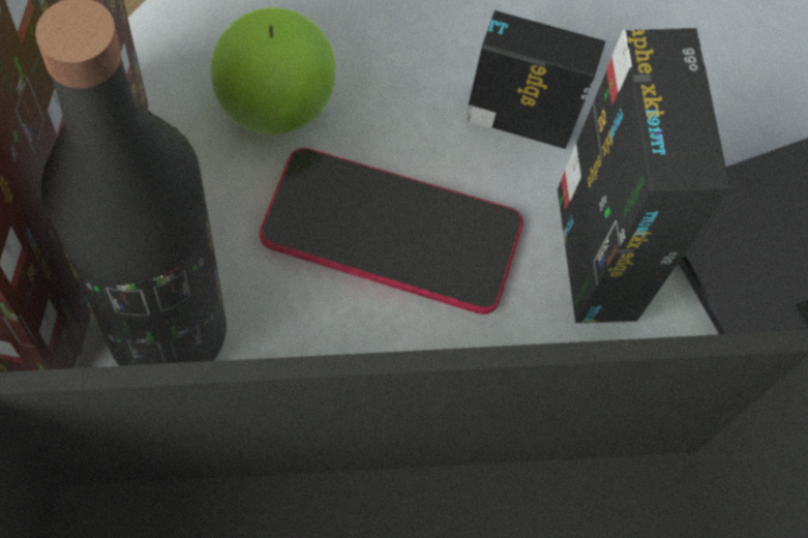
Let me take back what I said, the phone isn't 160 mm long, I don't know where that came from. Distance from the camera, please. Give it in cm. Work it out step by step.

Actual size ≈ 15.7 cm
Endpoints: (274, 193), (510, 265)
Apparent size = sqrt((510 - 274)^2 + (265 - 193)^2) = 247 px
Focal length ≈ 1130 px
Distance = focal length * actual size / apparent size = 1130 * 15.7 / 247 = 71.8 cm
